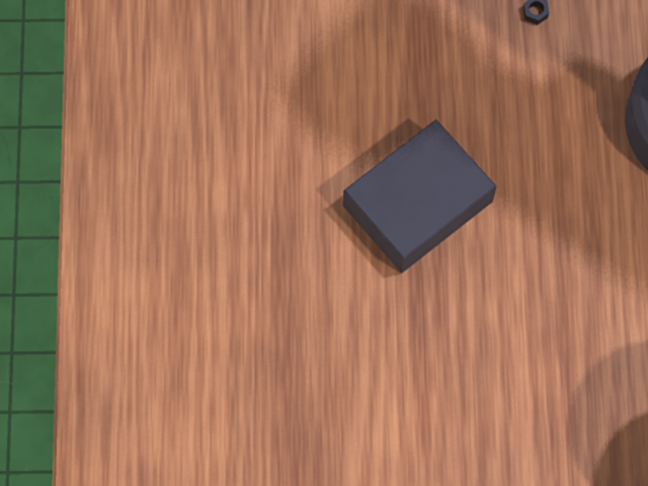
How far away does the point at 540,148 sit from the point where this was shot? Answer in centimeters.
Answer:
Around 109.9 cm.
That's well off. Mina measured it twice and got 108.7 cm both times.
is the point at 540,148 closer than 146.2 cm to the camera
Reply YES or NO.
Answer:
YES.
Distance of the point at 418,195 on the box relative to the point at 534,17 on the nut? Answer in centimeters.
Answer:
Around 12.8 cm.
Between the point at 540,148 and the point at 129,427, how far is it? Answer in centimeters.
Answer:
Around 26.1 cm.
